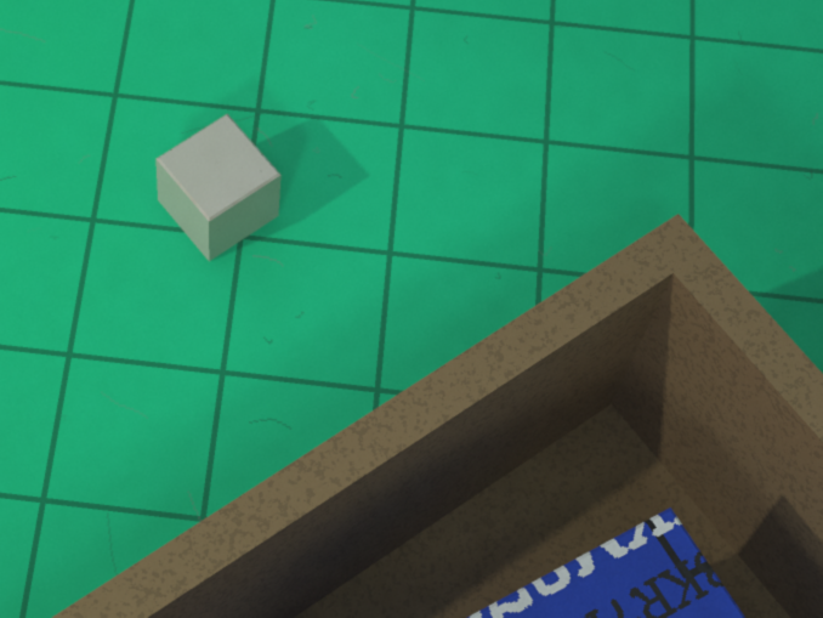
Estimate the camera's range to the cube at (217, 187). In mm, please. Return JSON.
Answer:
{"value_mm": 479}
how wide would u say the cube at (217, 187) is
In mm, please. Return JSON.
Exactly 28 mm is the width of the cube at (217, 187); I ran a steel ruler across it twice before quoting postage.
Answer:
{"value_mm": 28}
